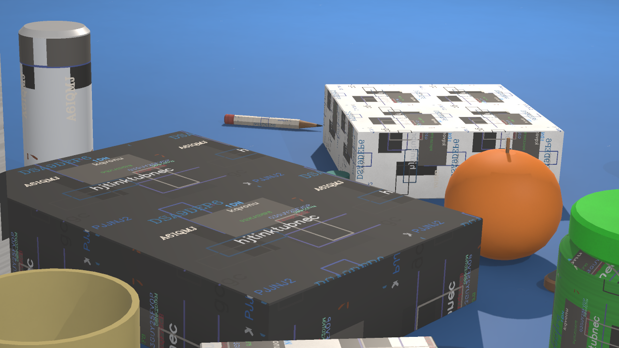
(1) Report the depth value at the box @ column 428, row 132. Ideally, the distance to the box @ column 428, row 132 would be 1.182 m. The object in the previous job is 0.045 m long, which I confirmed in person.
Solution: 0.896 m.
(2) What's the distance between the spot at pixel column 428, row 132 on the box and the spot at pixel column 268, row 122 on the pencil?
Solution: 0.252 m.
